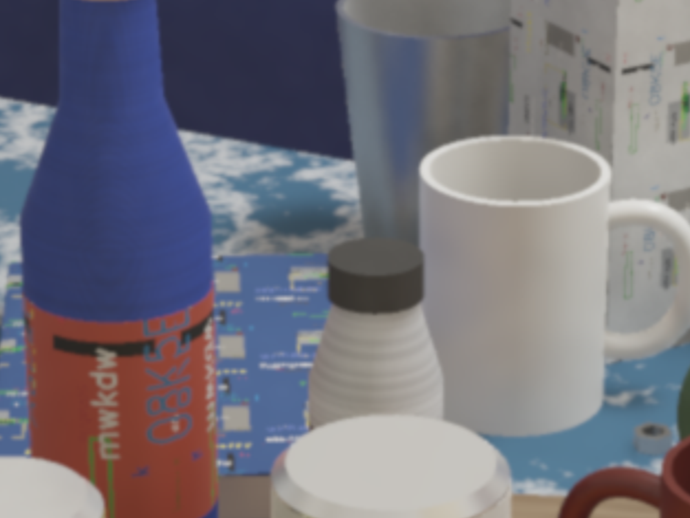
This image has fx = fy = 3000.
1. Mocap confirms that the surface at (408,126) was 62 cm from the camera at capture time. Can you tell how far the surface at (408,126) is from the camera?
62 cm
